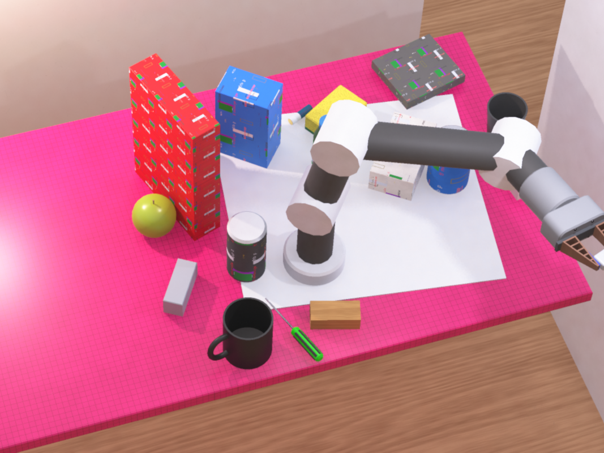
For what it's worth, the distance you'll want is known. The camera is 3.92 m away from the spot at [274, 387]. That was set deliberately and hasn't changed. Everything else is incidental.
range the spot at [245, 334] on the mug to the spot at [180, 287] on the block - 0.13 m
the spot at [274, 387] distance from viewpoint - 3.92 m
